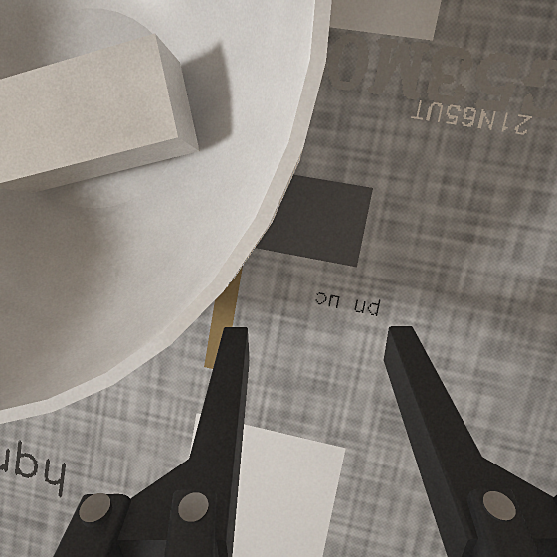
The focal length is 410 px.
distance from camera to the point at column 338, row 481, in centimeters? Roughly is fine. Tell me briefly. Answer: Estimated at 16 cm.
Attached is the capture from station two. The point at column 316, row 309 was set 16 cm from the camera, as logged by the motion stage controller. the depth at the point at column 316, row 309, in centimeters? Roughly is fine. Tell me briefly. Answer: According to the information above, 16 cm.
